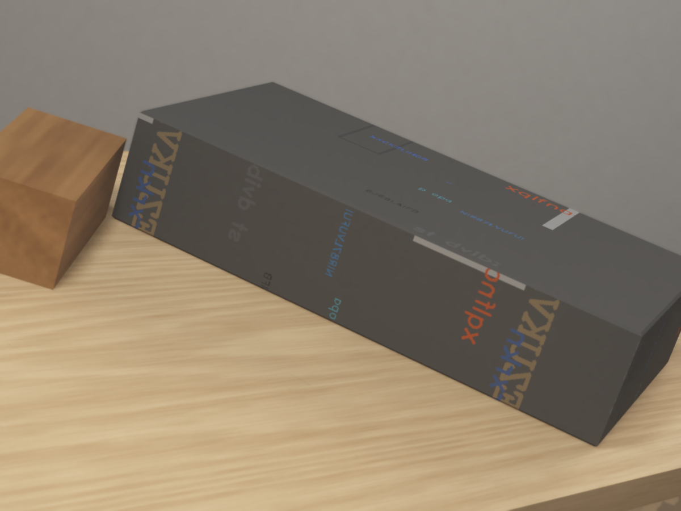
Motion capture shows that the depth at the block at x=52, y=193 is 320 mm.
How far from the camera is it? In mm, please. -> 320 mm.
